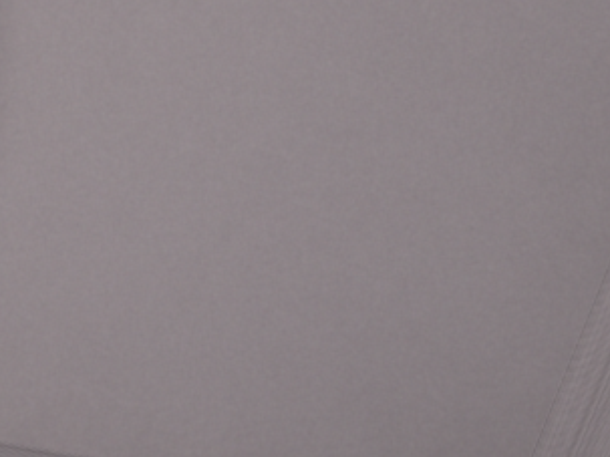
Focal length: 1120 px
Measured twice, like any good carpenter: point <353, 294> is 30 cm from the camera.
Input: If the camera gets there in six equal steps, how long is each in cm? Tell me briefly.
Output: Going by the figure you gave, it's 5 cm.
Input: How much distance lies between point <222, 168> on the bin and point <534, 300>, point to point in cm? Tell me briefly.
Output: It comes to 9.2 cm.
